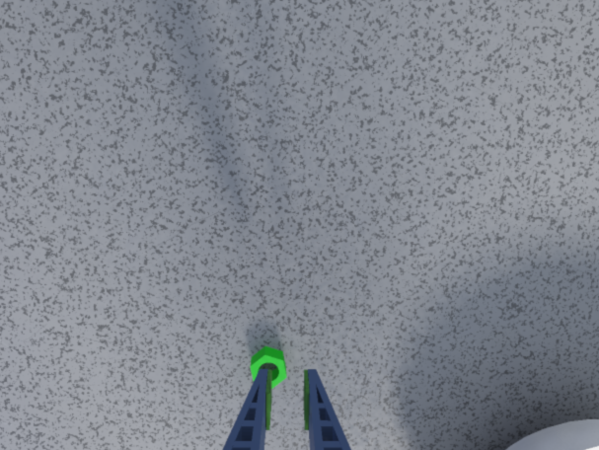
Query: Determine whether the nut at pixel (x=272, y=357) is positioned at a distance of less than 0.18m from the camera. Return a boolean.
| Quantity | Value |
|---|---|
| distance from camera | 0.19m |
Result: false
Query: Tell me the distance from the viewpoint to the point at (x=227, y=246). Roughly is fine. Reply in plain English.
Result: That's 0.19m.
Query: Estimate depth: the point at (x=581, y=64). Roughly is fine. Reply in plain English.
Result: That's 0.18m.
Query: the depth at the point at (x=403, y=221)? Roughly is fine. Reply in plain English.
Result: 0.19m from the camera.
